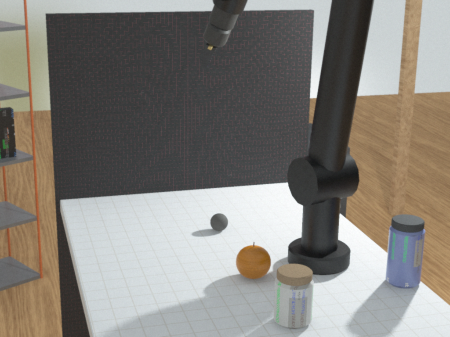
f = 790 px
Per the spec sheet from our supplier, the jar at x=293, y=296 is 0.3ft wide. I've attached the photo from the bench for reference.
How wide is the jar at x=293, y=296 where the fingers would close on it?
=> 0.3ft.
